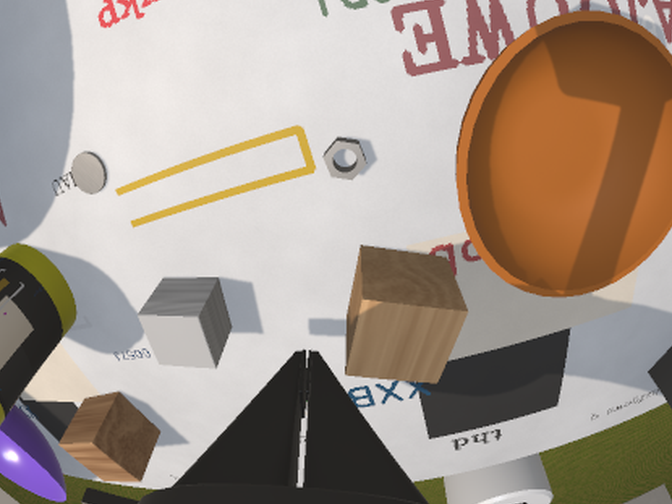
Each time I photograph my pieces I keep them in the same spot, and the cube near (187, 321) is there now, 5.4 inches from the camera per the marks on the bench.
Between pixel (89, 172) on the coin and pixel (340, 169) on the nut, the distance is 4.1 inches.
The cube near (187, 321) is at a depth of 5.4 inches.
